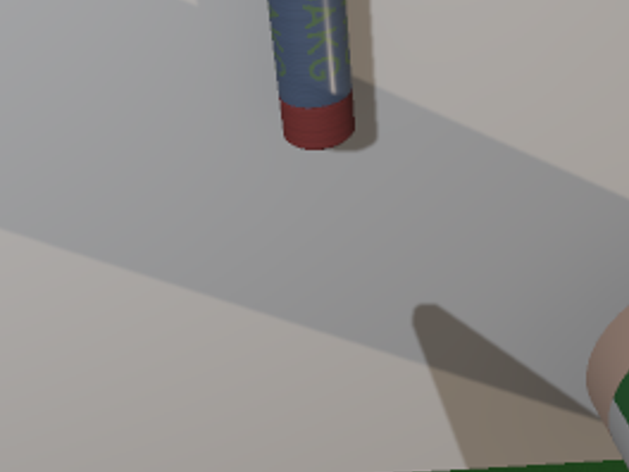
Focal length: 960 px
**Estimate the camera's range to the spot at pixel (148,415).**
0.259 m

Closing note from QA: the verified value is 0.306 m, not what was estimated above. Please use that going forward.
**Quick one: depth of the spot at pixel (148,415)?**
0.306 m

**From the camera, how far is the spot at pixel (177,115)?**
0.246 m

